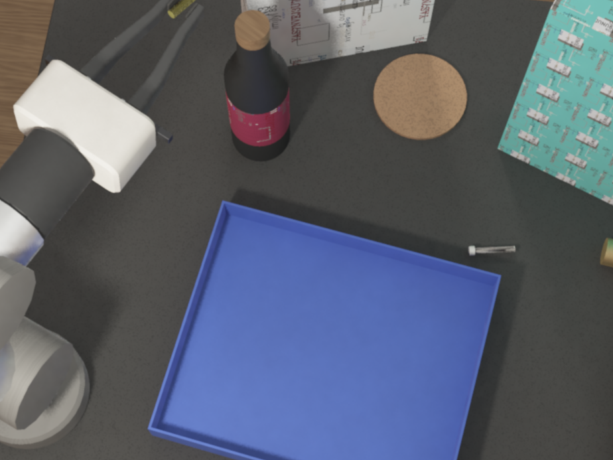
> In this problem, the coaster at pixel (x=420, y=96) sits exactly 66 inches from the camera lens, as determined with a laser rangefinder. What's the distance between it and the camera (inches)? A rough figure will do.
66
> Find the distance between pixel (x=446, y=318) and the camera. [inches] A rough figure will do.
62
